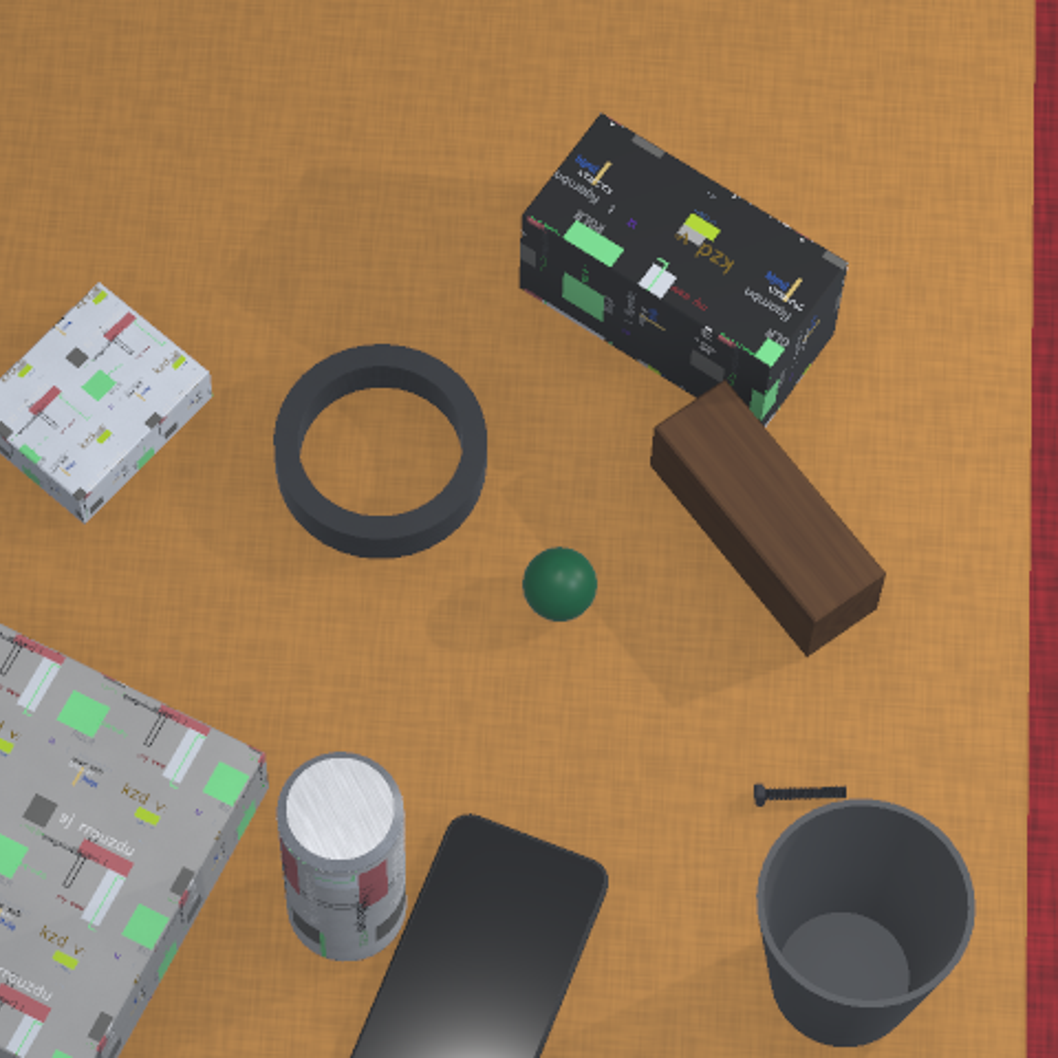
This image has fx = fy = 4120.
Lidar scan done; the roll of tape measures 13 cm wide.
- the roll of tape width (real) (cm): 13
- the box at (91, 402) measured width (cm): 12
